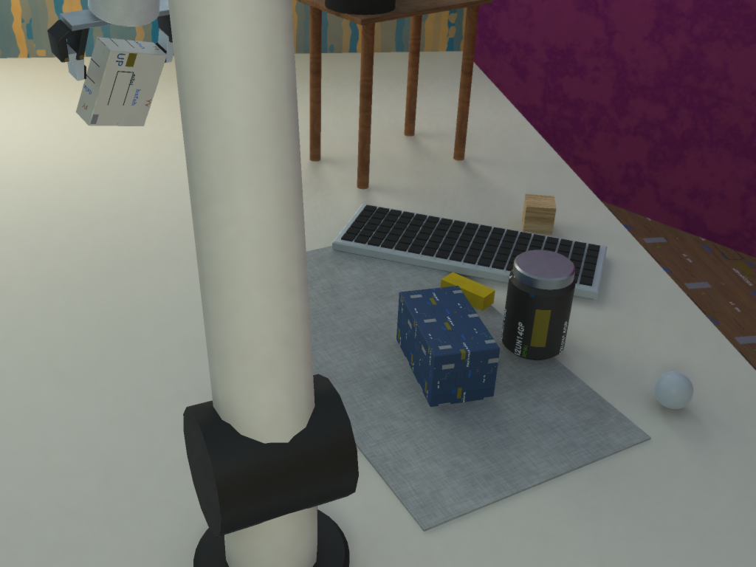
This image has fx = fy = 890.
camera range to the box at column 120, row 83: 89.4 centimetres
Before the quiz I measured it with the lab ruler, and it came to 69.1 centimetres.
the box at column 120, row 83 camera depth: 69.1 centimetres
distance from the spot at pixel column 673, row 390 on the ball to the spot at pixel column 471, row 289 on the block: 21.7 centimetres
